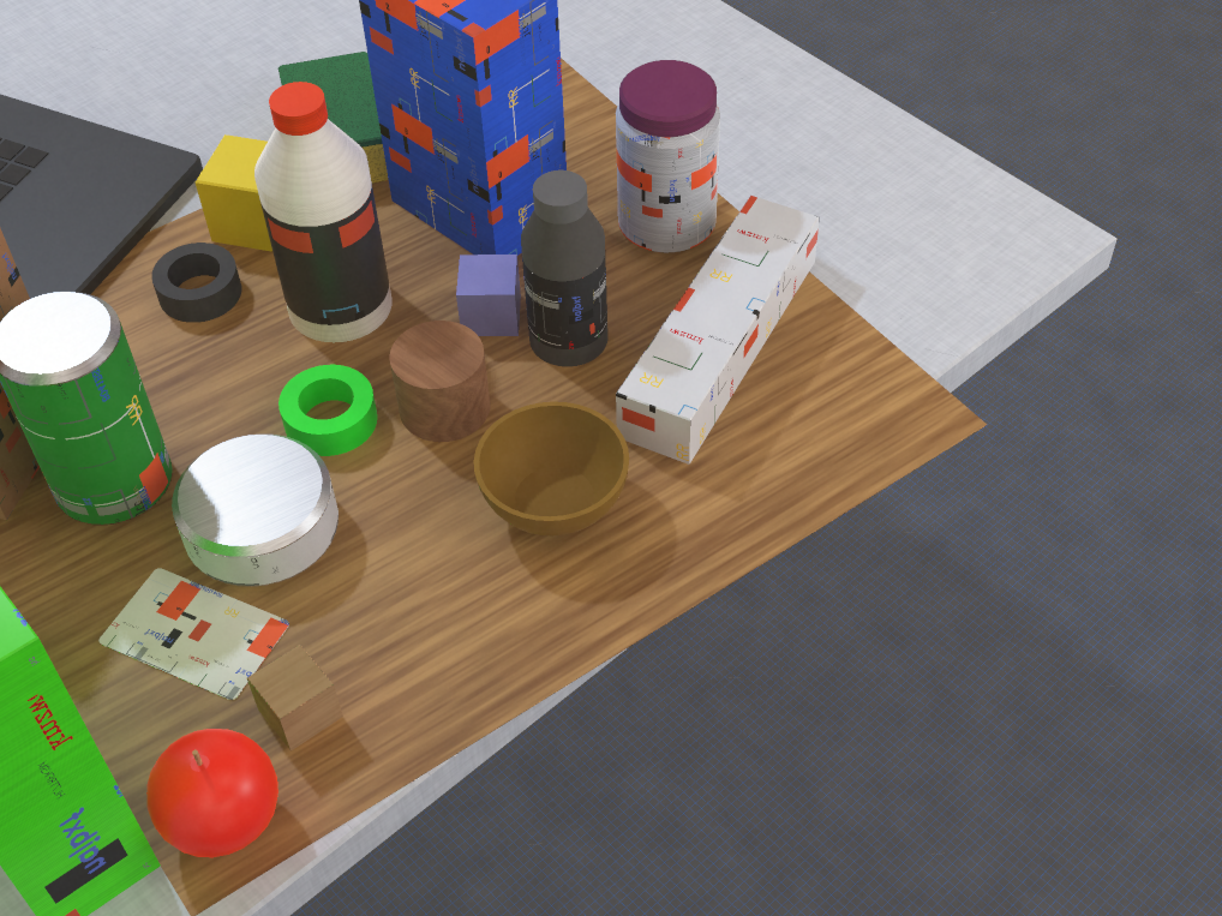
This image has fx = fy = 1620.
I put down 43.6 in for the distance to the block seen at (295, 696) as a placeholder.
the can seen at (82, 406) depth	32.5 in
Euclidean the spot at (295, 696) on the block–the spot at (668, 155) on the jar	15.5 in
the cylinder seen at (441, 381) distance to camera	35.7 in
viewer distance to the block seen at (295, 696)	31.3 in
